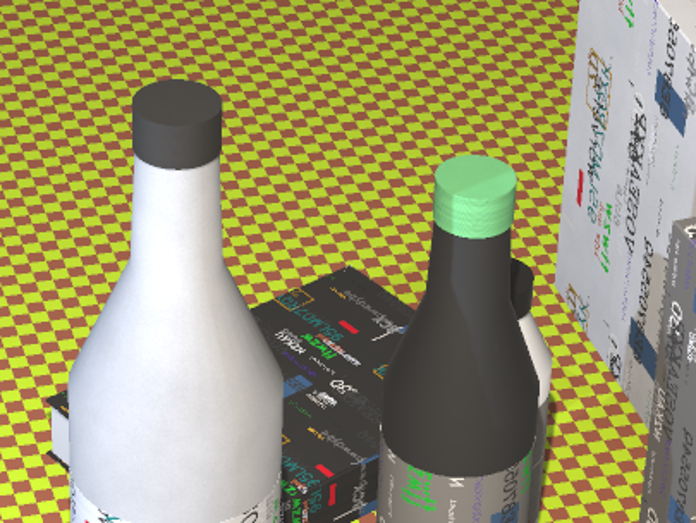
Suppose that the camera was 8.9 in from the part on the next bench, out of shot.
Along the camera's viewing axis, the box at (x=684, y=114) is 51 in out.
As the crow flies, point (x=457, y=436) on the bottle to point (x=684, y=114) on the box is 8.3 in.
